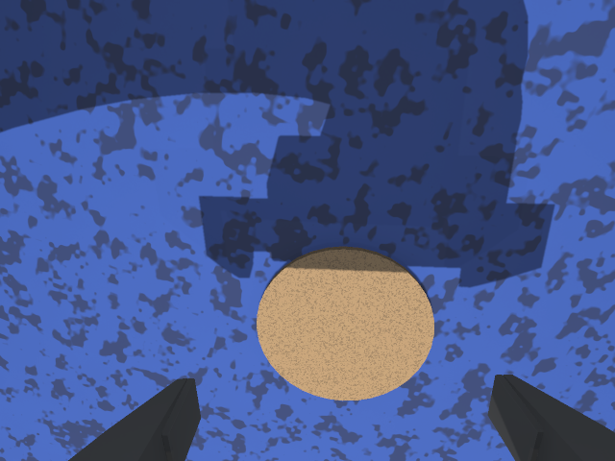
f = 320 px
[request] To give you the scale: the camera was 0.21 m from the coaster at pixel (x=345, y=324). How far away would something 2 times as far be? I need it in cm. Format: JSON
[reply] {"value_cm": 42}
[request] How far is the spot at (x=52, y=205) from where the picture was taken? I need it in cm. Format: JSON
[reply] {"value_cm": 20.7}
